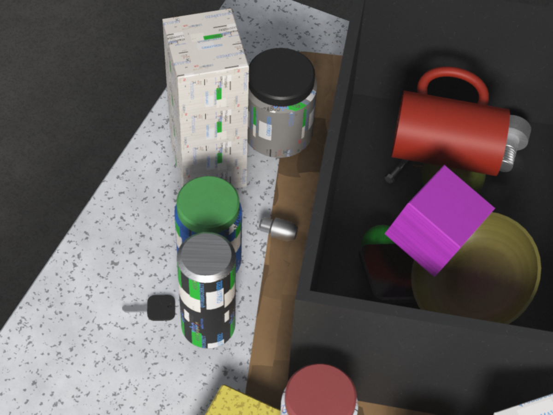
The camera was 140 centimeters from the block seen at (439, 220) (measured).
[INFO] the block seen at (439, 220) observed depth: 140 centimeters.
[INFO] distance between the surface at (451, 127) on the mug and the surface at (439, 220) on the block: 16.1 centimeters.
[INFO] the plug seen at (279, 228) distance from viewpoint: 159.8 centimeters.
